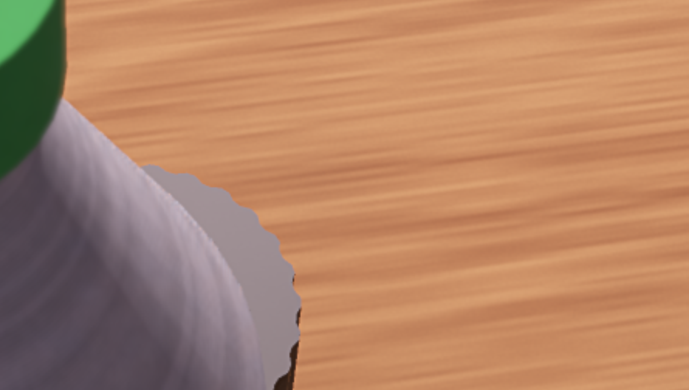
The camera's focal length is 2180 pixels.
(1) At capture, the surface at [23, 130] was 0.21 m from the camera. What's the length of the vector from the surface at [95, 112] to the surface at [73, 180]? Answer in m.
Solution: 0.3 m
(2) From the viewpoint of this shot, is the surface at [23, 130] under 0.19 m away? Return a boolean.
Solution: false
